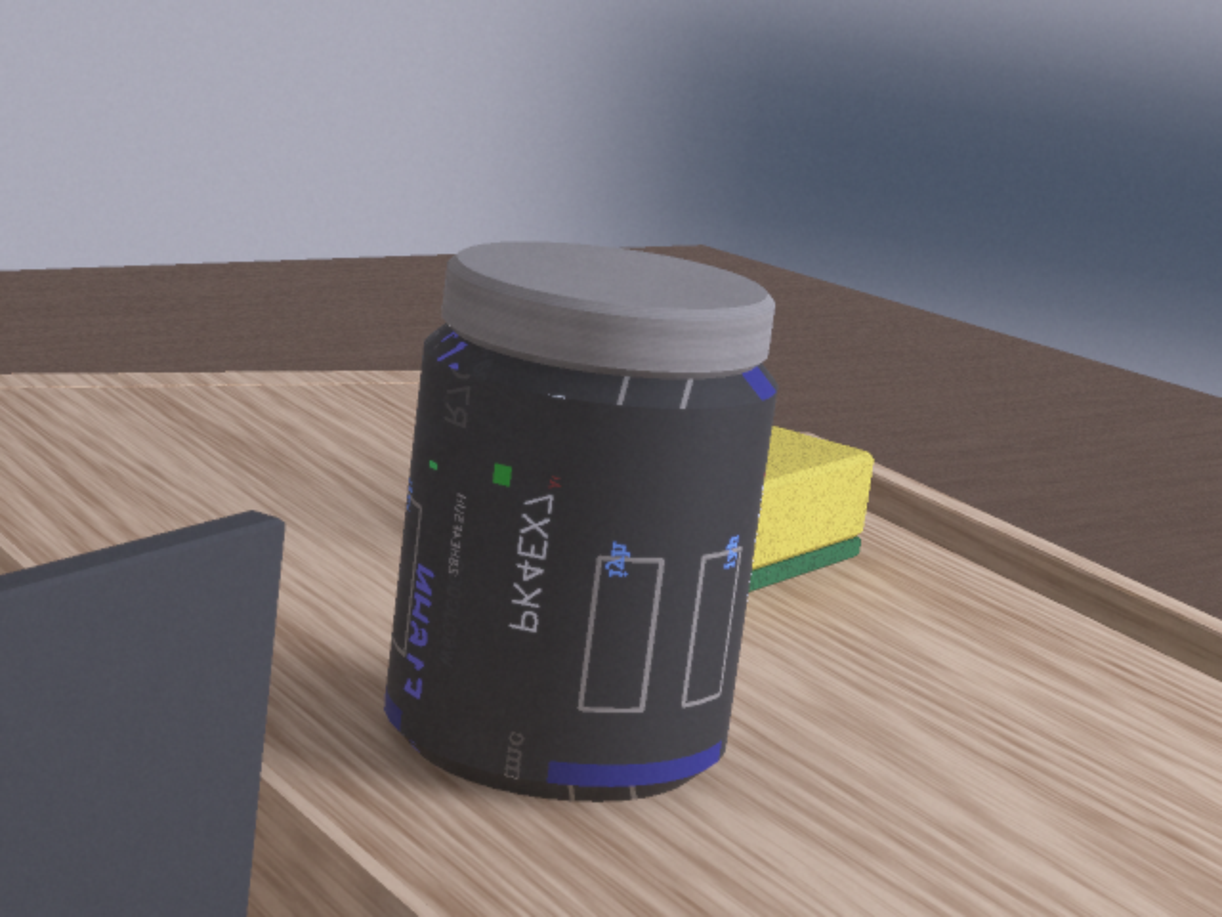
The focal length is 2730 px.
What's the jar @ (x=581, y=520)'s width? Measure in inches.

3 inches.

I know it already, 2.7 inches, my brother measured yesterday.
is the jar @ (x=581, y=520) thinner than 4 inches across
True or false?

True.

